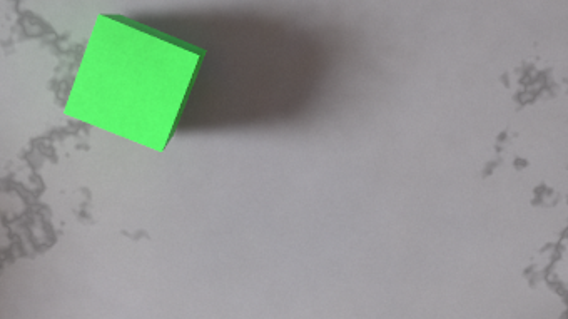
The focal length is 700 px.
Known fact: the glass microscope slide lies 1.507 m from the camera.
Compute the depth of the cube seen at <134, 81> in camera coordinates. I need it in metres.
0.142m
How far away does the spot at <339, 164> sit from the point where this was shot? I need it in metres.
0.169m
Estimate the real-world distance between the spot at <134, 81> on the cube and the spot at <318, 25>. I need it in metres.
0.046m
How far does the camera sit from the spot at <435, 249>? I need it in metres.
0.174m
